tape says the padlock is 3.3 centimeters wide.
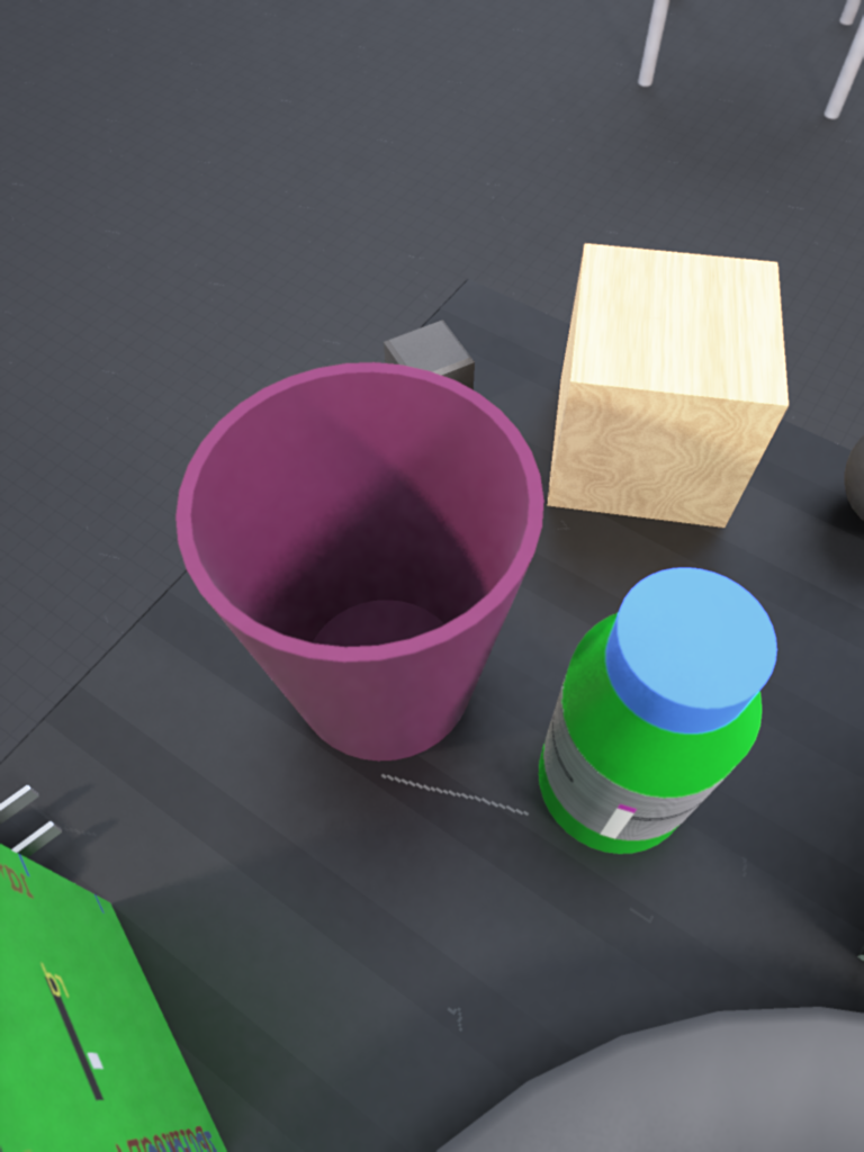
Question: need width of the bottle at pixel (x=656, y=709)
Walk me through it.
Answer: Distance ~ 18.0 cm
Opposite edges: (582, 640), (725, 777)
Apparent size = sqrt((725 - 582)**2 + (777 - 640)**2) = 198 px
Focal length ~ 840 px
Actual size = distance * apparent size / focal length = 18.0 * 198 / 840 = 4.2 cm
